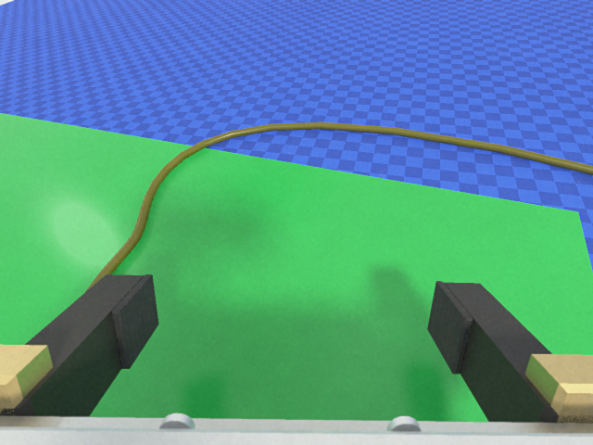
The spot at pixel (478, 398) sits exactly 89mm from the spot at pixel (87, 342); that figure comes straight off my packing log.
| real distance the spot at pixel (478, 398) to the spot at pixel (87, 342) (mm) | 89 |
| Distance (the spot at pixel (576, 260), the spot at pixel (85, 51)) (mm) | 454 |
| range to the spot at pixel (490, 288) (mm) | 132 |
